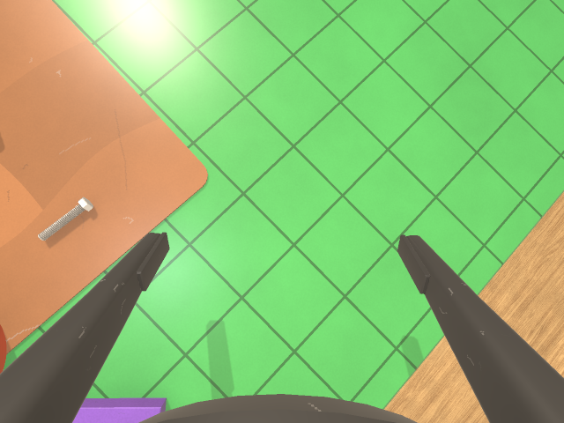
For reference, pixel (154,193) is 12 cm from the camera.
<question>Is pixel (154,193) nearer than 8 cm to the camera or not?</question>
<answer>No</answer>
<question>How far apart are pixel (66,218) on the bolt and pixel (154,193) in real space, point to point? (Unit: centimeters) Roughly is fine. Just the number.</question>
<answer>3</answer>
